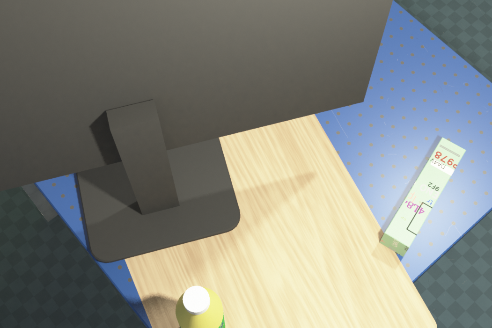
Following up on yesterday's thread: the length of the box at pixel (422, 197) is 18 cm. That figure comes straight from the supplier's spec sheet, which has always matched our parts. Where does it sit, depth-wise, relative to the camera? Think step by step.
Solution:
True span = 18.0 cm (given)
Opposite edges: (391, 249), (454, 144)
Span in the image = √((454 − 391)² + (249 − 144)²) = 122 px
Focal length ≈ 720 px
Distance = focal length × true span / span in the image = 720 × 18.0 / 122 = 106.2 cm
